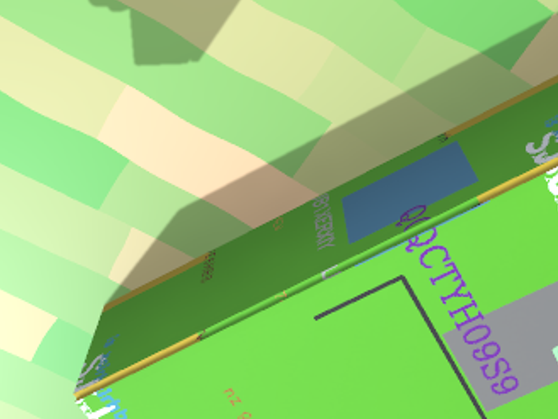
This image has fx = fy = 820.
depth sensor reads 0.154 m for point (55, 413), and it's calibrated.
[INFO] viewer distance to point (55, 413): 0.154 m
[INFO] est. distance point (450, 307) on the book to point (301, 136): 0.036 m
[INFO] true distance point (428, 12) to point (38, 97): 0.061 m
